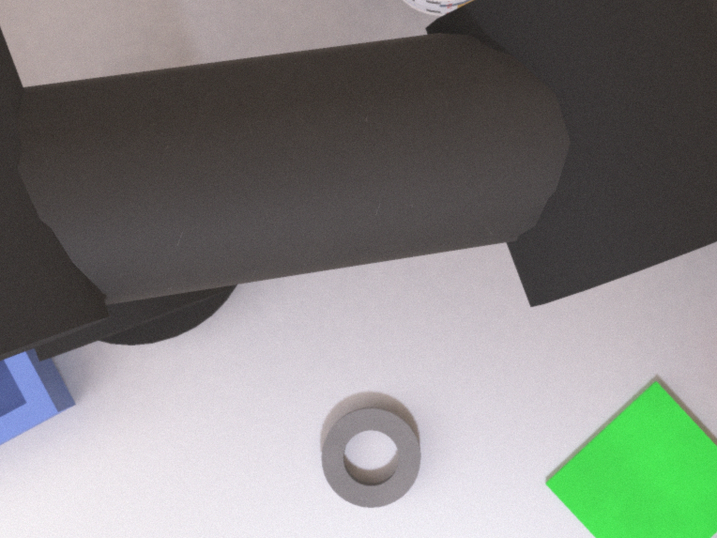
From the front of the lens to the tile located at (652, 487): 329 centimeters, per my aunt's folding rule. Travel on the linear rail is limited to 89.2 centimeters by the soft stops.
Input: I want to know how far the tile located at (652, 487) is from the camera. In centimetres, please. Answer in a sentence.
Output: The distance from the camera to the tile located at (652, 487) is 329 centimeters.
